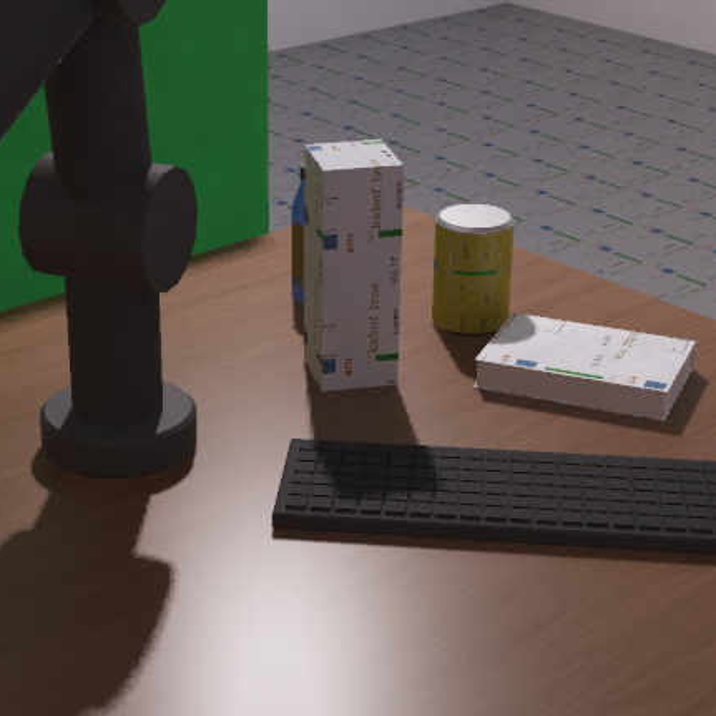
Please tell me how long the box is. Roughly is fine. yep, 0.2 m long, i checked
0.2 m
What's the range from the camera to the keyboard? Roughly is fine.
1.2 m
